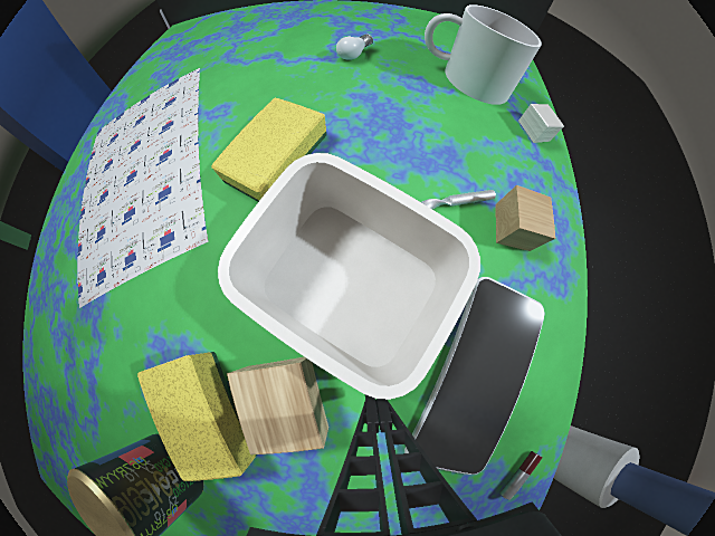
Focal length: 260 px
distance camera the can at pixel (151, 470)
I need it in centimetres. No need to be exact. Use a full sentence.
The distance between the lens and the can at pixel (151, 470) is 11 cm.
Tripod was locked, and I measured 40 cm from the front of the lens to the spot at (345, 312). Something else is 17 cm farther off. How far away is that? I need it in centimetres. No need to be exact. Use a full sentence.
That would be 57 cm.
